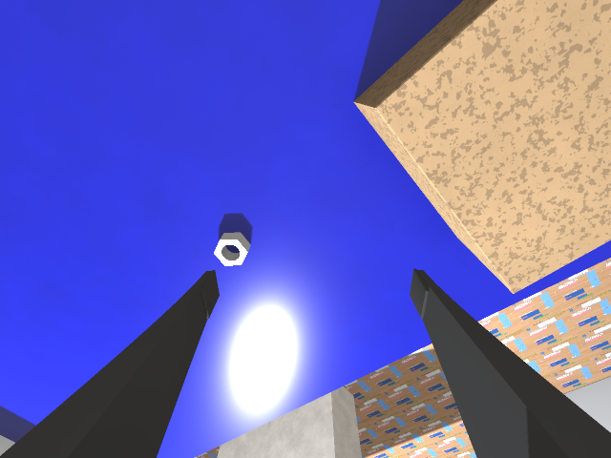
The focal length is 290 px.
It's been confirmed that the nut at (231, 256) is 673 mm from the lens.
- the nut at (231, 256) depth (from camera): 673 mm
